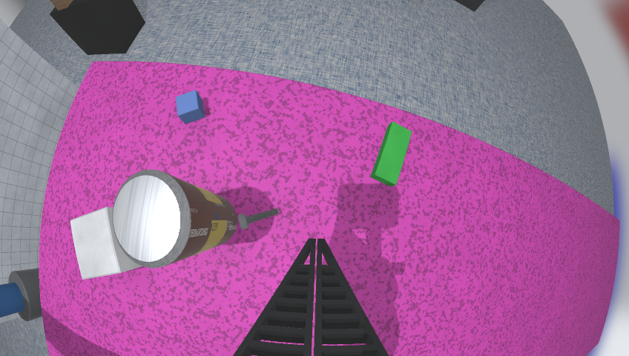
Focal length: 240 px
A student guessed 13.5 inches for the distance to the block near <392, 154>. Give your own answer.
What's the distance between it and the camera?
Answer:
9.9 inches.
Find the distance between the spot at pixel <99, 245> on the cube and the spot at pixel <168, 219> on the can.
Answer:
5.7 inches.
